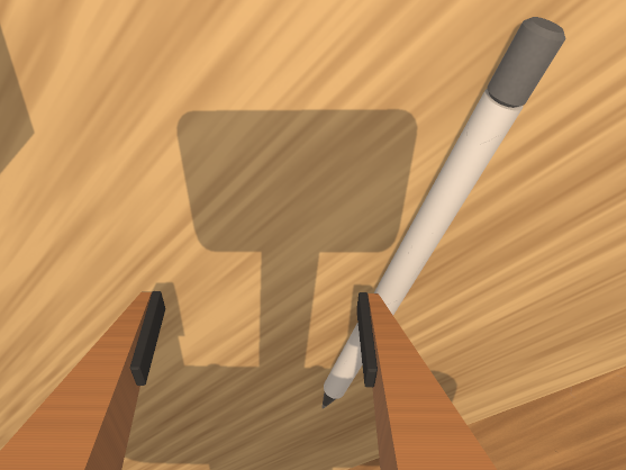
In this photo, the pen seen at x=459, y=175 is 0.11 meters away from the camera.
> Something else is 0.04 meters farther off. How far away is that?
It works out to 0.15 meters.
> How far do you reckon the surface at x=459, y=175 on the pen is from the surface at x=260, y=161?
Straight line: 0.045 meters.
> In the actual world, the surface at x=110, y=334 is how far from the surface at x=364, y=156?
Straight line: 0.074 meters.
